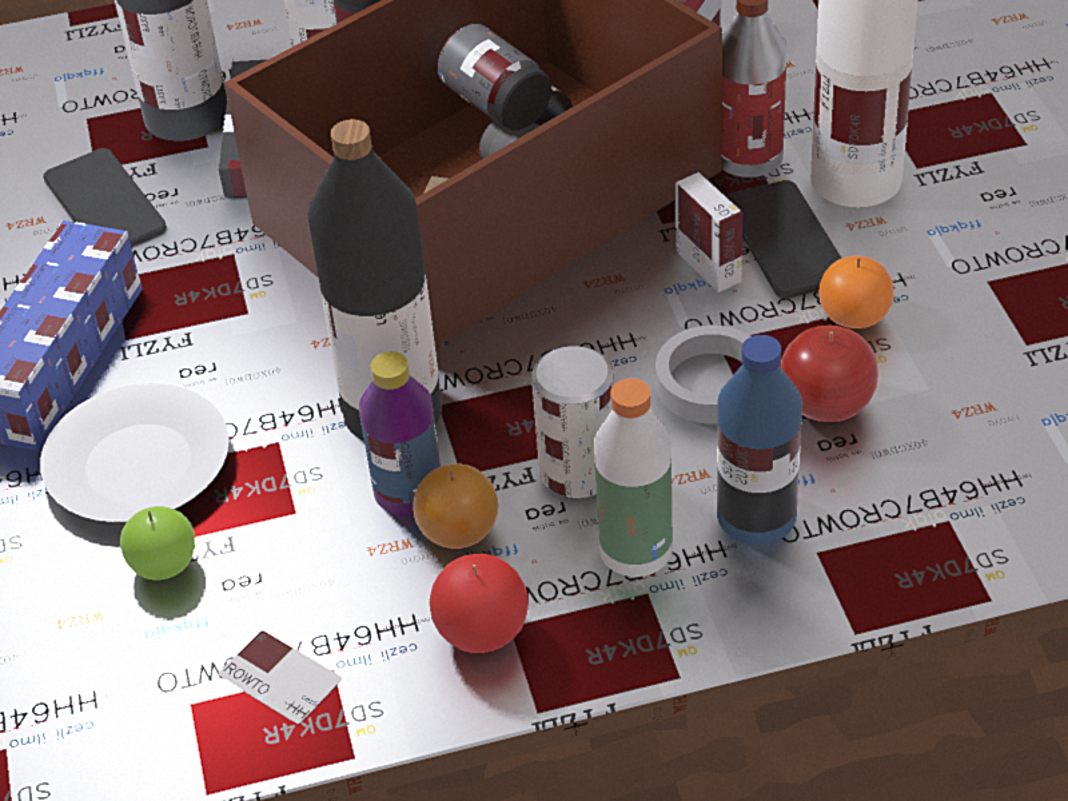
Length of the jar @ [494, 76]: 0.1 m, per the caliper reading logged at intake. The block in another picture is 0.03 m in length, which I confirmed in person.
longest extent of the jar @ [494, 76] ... 0.1 m
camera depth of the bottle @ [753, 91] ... 1.74 m
